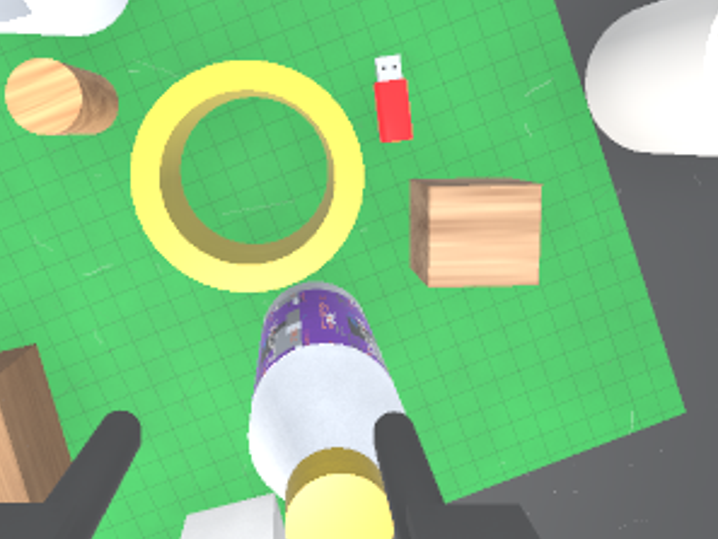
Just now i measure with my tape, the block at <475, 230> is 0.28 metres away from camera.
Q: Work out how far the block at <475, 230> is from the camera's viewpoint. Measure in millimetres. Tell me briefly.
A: In camera coordinates, the block at <475, 230> has a depth of 280 millimetres.
